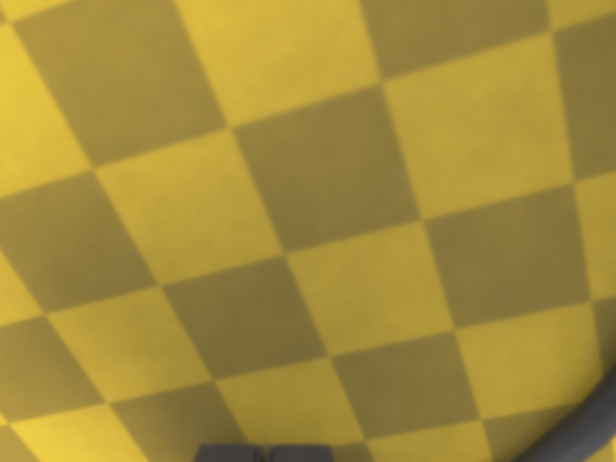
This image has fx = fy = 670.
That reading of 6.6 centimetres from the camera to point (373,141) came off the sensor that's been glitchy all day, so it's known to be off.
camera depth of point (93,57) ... 7.9 centimetres
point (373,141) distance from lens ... 8.1 centimetres
